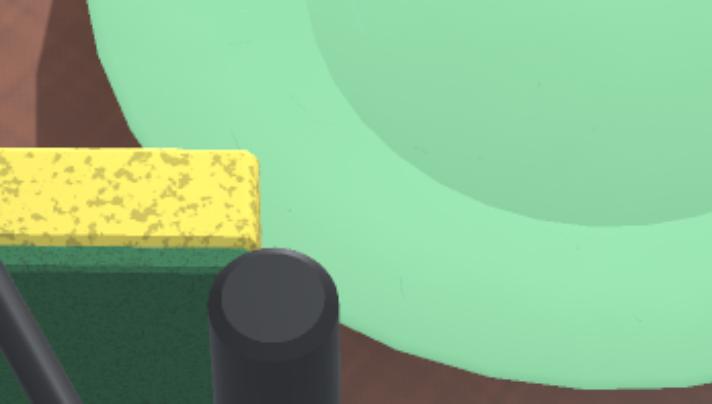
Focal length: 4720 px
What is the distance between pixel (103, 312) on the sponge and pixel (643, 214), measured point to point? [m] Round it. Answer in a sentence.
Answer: Measured in 3D, the distance from pixel (103, 312) on the sponge to pixel (643, 214) is 0.23 m.
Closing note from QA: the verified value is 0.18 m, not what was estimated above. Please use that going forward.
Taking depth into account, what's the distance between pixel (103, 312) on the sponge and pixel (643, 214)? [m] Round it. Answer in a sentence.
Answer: Between pixel (103, 312) on the sponge and pixel (643, 214), the distance is 0.18 m.
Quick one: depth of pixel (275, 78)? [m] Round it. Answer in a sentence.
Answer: Along the camera's viewing axis, pixel (275, 78) is 0.91 m out.
